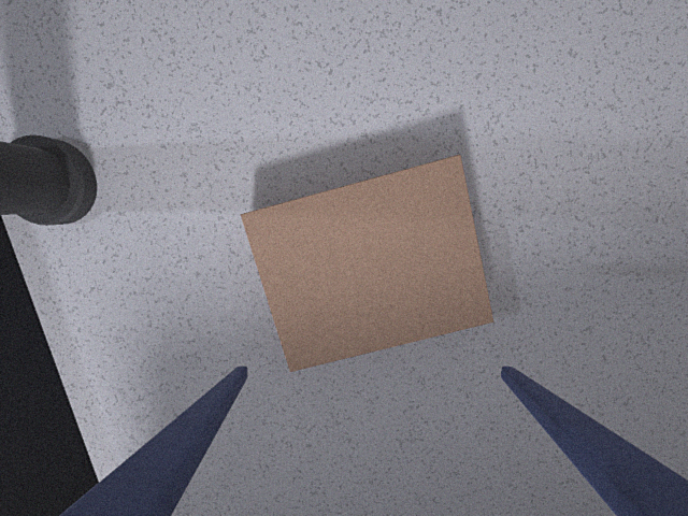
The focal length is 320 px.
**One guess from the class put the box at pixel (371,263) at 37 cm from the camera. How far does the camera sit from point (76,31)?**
Around 31.5 cm.

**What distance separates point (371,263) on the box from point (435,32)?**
Around 23.7 cm.

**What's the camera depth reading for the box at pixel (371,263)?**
Around 31.2 cm.

